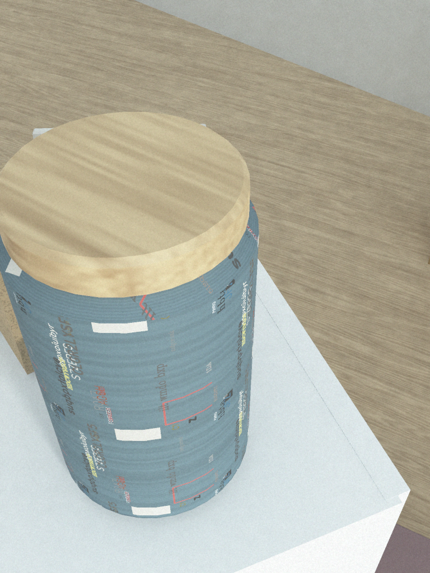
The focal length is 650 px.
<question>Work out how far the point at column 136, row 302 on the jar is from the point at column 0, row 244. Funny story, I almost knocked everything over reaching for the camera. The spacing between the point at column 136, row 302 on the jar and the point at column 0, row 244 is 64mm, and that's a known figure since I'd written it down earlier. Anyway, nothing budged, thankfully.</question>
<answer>Straight line: 64mm.</answer>
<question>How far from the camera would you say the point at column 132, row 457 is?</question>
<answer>Depth: 283mm.</answer>
